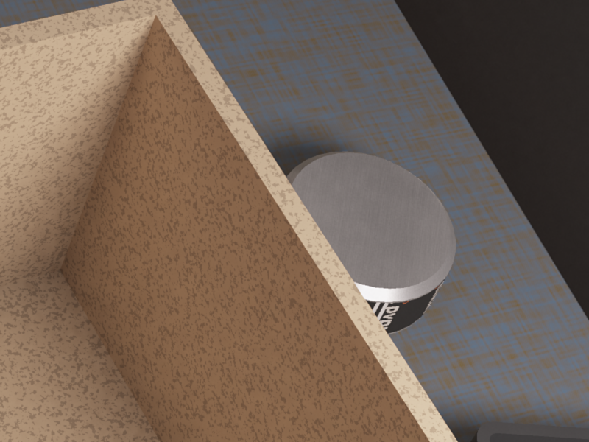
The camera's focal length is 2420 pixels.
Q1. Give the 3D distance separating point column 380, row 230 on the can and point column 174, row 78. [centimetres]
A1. 18 cm

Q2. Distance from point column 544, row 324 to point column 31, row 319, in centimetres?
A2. 25 cm

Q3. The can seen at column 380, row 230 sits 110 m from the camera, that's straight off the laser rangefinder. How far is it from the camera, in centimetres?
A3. About 108 cm, going by the photo. Is 110 m a typo?

